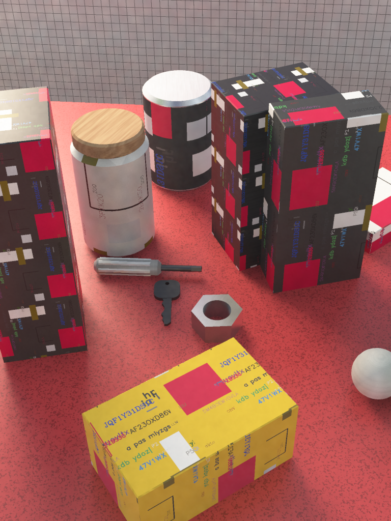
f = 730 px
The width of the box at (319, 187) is 0.093 meters.
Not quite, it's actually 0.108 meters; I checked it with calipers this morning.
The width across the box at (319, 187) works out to 0.108 meters.
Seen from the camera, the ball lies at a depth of 0.641 meters.
